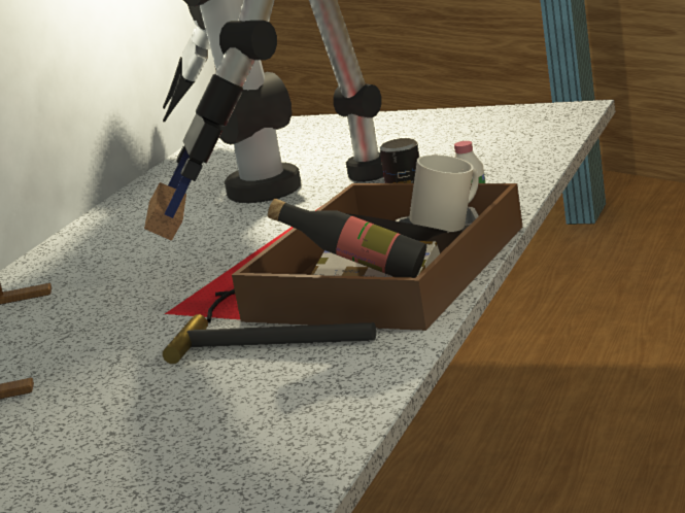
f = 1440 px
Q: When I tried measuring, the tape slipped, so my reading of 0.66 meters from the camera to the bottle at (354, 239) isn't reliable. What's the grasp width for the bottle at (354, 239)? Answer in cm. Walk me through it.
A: Distance from the camera ≈ 204.3 cm
Opposite edges: (338, 254), (353, 216)
Size in the image = √((353 - 338)² + (254 - 216)²) = 41 px
Actual size = distance from the camera × size in the image / focal length = 204.3 × 41 / 1440 = 5.8 cm
